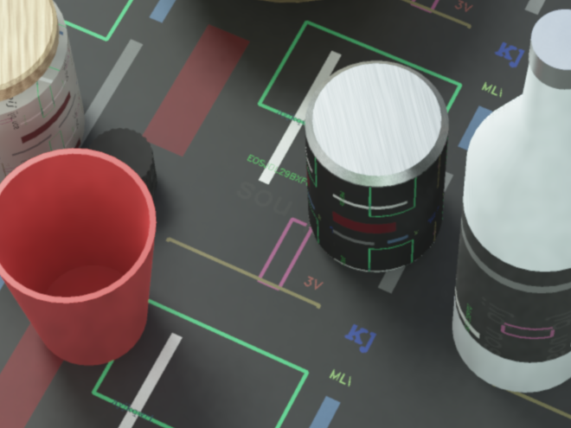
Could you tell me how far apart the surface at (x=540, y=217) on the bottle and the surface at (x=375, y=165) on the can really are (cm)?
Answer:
13.6 cm
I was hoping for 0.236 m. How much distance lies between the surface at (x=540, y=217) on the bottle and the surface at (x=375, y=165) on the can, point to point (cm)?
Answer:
13.6 cm
